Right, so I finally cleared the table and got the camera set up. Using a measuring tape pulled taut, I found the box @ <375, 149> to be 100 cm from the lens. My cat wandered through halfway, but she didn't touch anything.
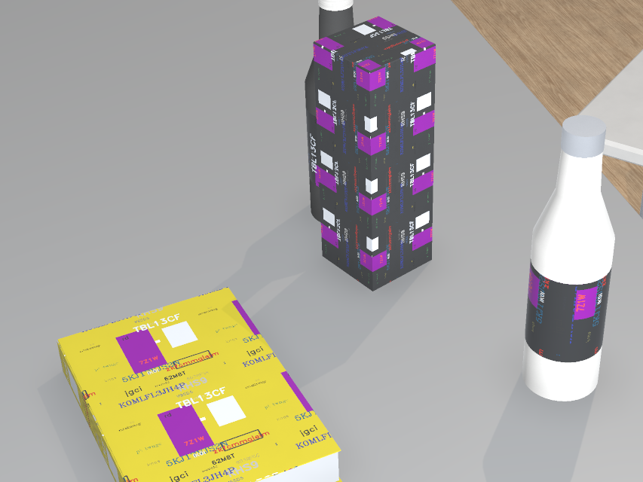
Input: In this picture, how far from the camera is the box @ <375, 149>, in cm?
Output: 100 cm
